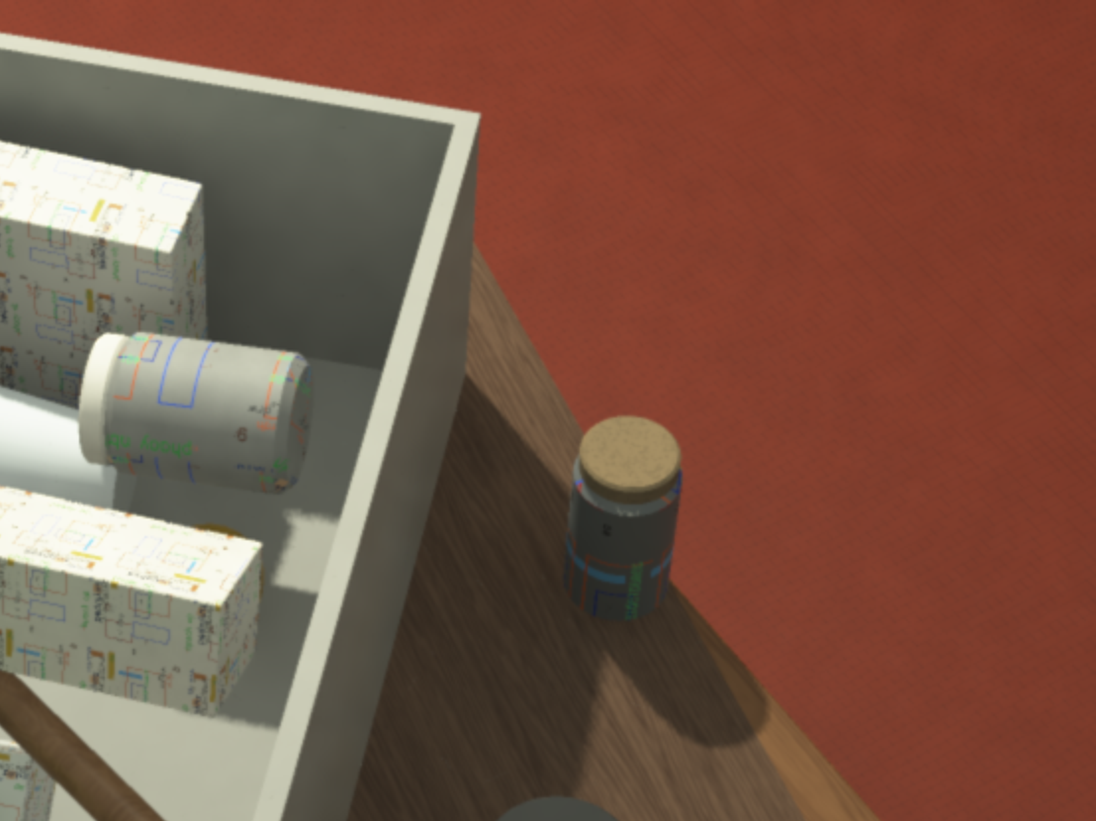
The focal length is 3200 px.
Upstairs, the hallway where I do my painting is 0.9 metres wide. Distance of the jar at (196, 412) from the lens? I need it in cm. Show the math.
True size ≈ 12.8 cm
Edge pixels: (82, 396), (310, 427)
Size in the image = √((310 − 82)² + (427 − 396)²) = 230 px
Depth = focal length × true size ÷ size in the image = 3200 × 12.8 ÷ 230 = 178.1 cm
